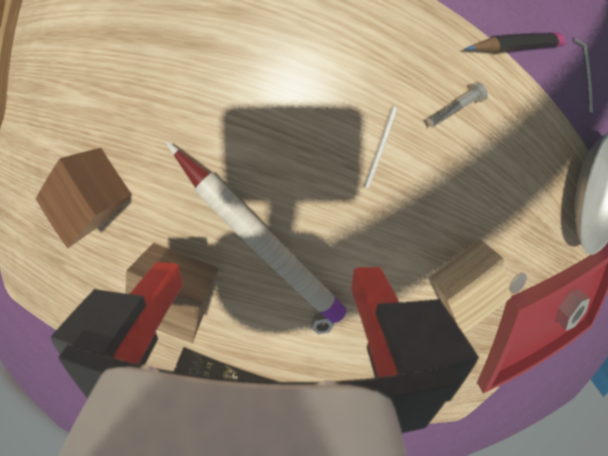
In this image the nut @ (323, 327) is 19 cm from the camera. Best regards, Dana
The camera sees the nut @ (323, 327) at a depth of 19 cm.
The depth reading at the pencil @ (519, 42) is 10.5 cm.
